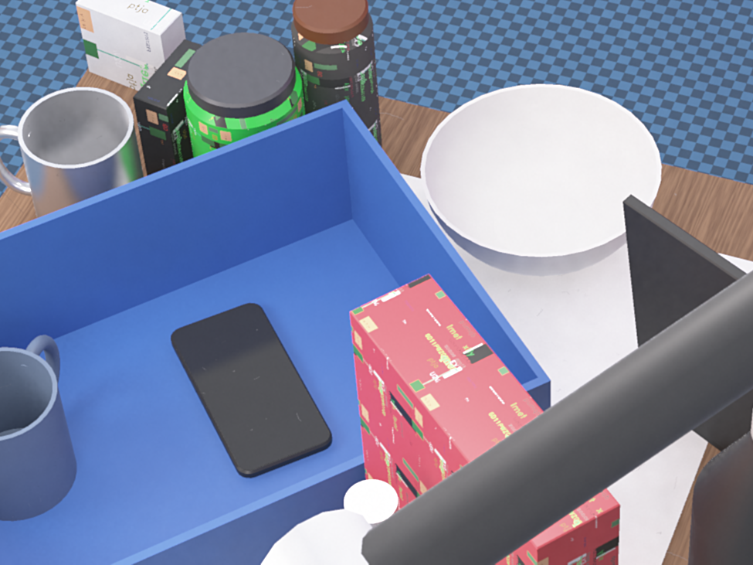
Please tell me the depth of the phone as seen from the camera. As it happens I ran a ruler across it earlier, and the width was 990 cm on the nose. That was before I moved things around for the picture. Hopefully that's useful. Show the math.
990 cm can't be right, so I'll go by the picture.
Actual size ≈ 7.1 cm
Edges: (206, 412), (294, 366)
Size in pixels = sqrt((294 - 206)^2 + (412 - 366)^2) = 99 px
Focal length ≈ 2390 px
Distance = focal length * actual size / size in pixels = 2390 * 7.1 / 99 = 171.4 cm
